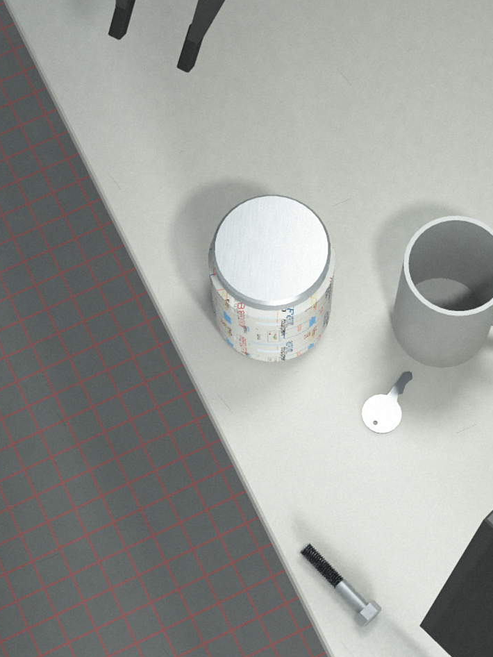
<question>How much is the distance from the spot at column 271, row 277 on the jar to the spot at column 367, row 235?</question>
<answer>about 15.5 centimetres</answer>
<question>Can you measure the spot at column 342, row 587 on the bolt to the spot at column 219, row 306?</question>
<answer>about 20.3 centimetres</answer>
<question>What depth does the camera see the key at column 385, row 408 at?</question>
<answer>about 108.3 centimetres</answer>
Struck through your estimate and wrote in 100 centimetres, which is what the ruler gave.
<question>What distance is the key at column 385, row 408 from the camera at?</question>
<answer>100 centimetres</answer>
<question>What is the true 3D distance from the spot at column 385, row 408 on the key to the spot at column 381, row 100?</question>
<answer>about 22 centimetres</answer>
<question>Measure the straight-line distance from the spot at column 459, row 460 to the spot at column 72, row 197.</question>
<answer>about 98.4 centimetres</answer>
